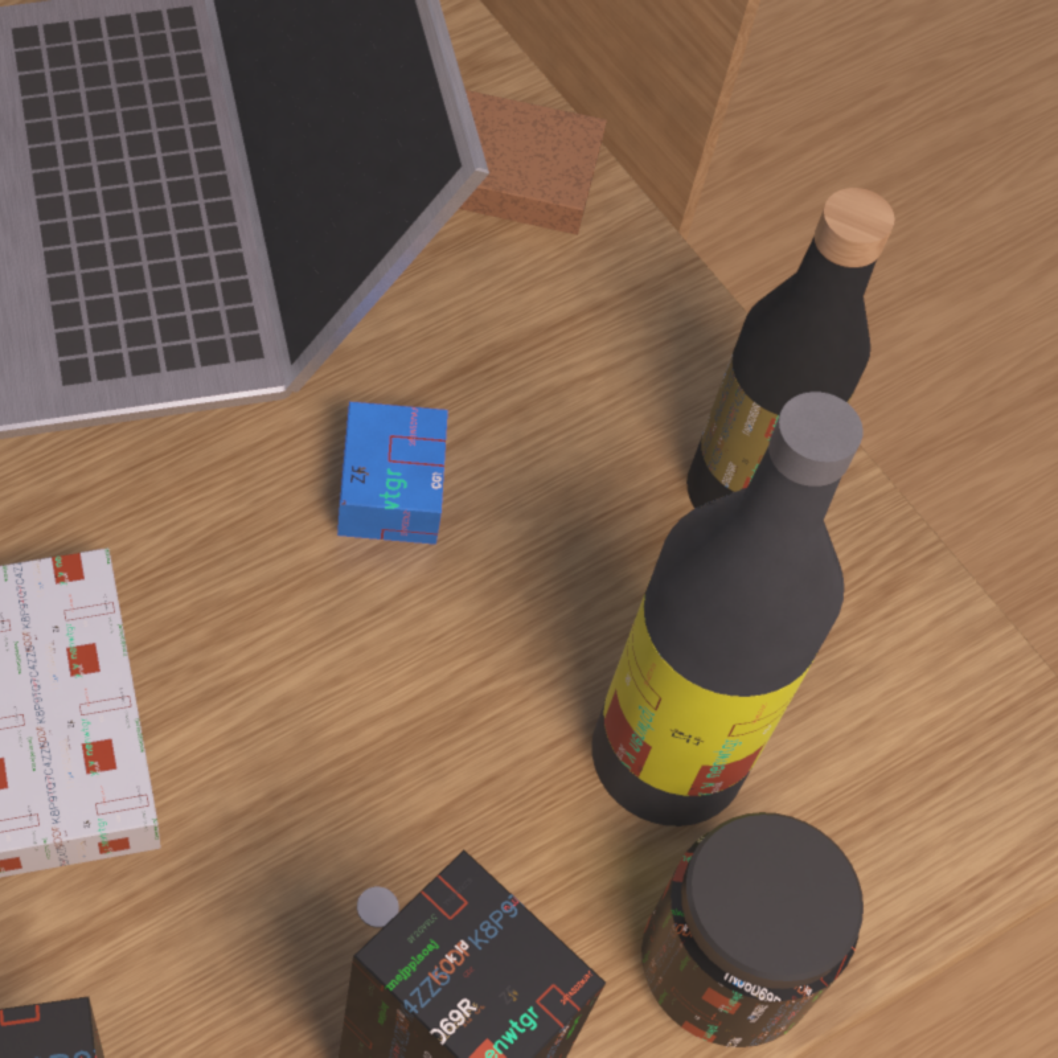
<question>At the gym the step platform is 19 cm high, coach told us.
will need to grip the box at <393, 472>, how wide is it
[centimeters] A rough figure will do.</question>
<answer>5 cm</answer>
